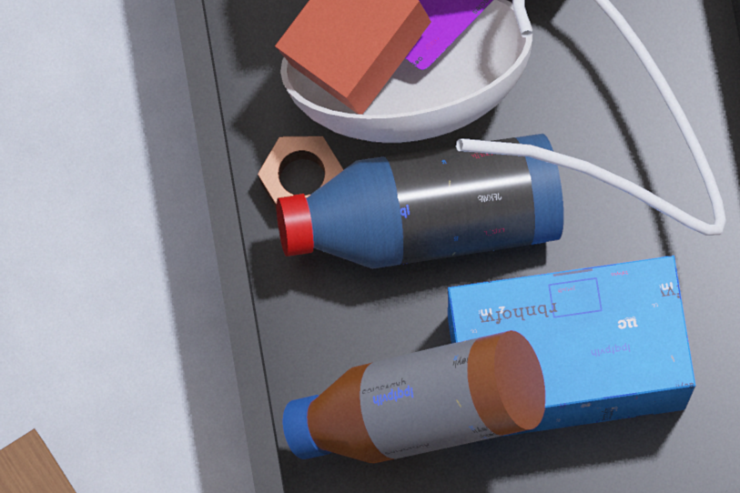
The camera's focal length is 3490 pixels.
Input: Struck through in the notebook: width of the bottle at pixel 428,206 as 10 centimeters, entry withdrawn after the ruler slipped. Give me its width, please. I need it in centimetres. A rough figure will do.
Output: Somewhere near 5 centimeters.
